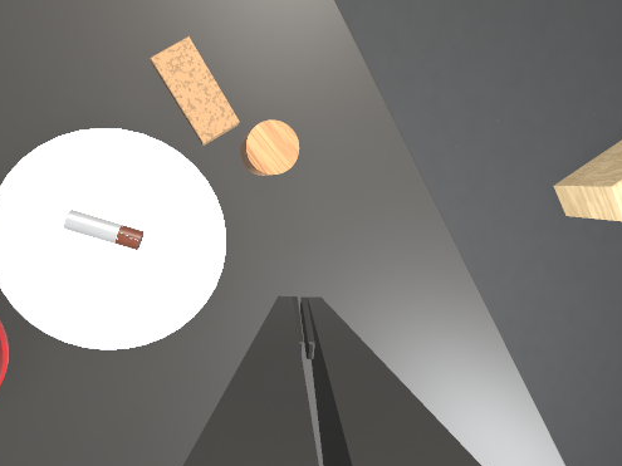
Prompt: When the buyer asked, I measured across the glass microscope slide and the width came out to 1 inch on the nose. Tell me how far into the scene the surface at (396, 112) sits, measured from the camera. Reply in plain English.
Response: Seen from the camera, the surface at (396, 112) lies at a depth of 54.4 inches.

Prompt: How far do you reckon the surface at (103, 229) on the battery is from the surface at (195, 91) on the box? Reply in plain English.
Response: The 3D distance between the surface at (103, 229) on the battery and the surface at (195, 91) on the box comes to 5.9 inches.

